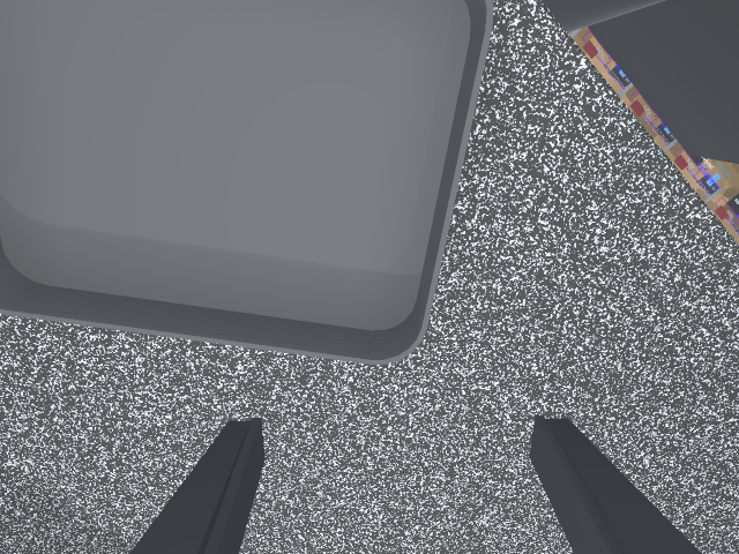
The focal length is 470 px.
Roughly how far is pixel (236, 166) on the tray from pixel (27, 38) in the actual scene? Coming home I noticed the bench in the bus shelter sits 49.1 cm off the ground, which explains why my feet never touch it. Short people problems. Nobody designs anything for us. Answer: Roughly 12.1 cm
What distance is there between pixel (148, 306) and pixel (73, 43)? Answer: Roughly 14.7 cm
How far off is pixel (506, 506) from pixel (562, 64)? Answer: Roughly 30.6 cm
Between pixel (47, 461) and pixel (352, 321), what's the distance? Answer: Roughly 25.3 cm
